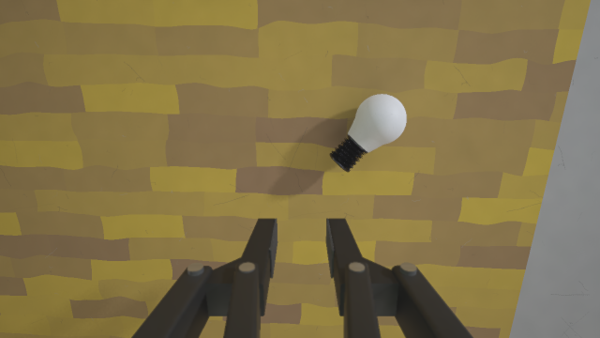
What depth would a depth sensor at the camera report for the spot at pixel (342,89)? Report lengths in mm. 164
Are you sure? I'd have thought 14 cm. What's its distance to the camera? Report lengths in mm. 164
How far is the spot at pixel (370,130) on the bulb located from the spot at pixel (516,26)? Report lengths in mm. 86
